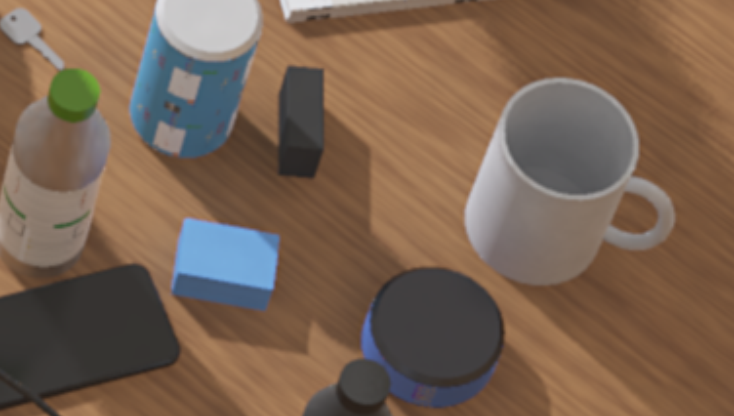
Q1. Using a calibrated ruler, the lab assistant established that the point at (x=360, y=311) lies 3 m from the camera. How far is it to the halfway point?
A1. 1.5 m.

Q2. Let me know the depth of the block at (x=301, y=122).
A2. 3.02 m.

